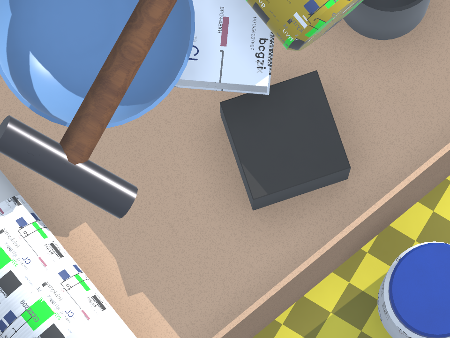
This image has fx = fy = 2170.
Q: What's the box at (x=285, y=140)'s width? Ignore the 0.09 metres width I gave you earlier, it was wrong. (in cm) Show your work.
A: Distance from the camera ≈ 170.8 cm
Endpoints: (234, 156), (335, 123)
Size in the image = √((335 - 234)² + (156 - 123)²) = 106 px
Real size = distance from the camera · size in the image / focal length = 170.8 · 106 / 2170 = 8.3 cm
